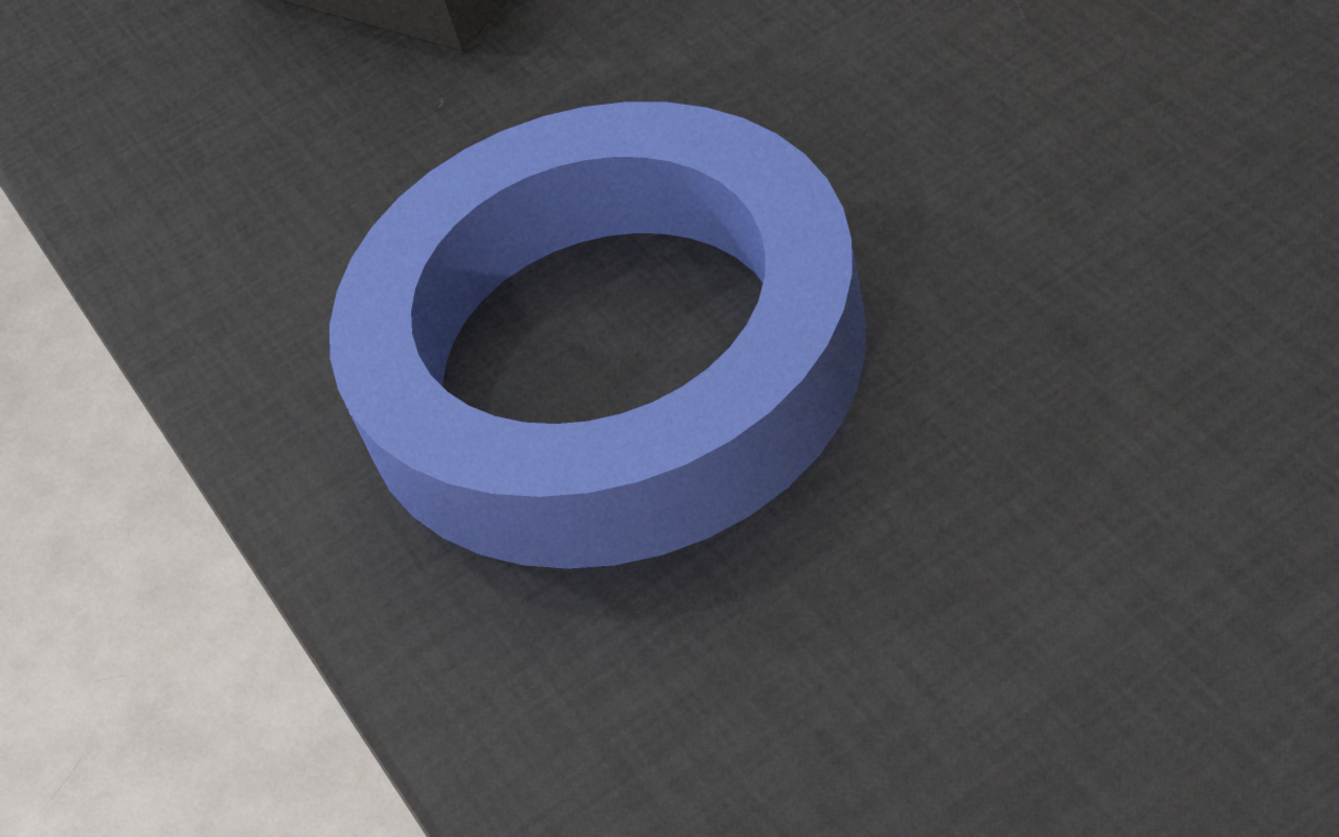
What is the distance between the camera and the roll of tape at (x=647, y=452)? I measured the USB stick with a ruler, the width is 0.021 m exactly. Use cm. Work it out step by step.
Real size ≈ 10.8 cm
Edge pixels: (344, 400), (856, 272)
Apparent size = √((856 - 344)² + (400 - 272)²) = 528 px
Focal length ≈ 1980 px
Depth = focal length × real size / apparent size = 1980 × 10.8 / 528 = 40.5 cm
